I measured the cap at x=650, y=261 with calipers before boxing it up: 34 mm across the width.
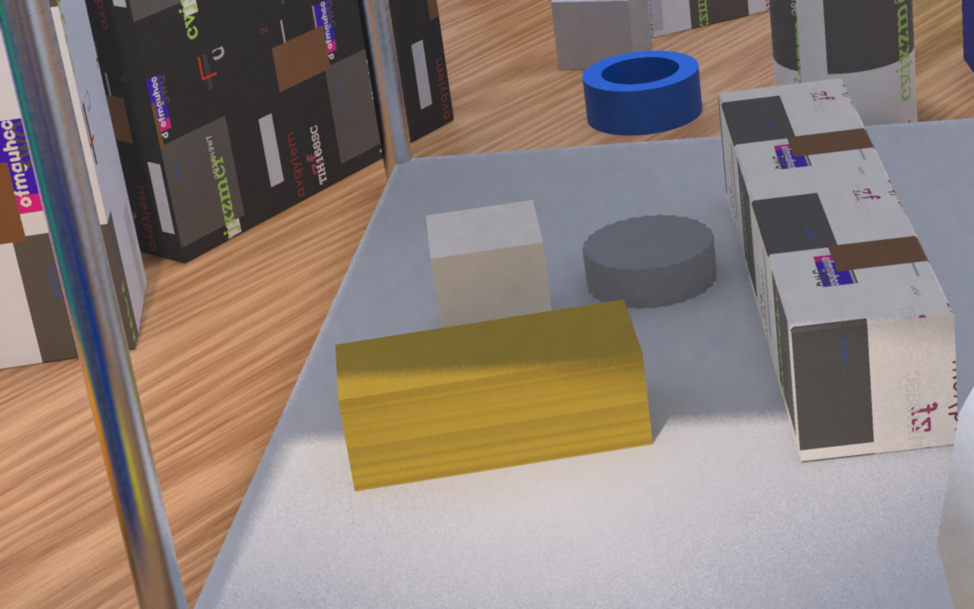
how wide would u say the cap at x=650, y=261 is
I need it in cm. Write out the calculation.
Physical size ≈ 3.4 cm (from the question)
No estimate is needed, so the answer is 3.4 cm.
